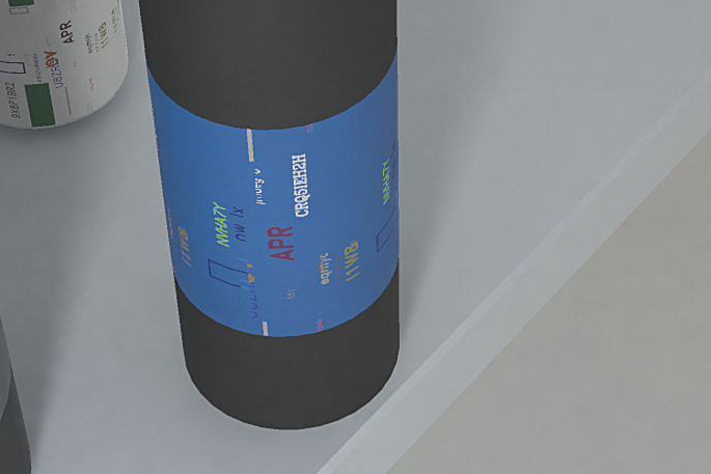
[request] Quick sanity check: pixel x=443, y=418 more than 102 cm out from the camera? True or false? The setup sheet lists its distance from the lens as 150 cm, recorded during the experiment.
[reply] true
